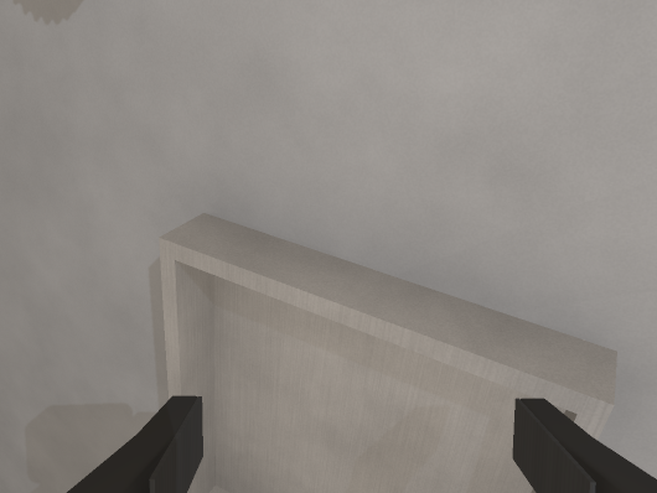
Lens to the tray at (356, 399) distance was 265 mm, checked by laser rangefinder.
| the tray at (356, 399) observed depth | 265 mm. |
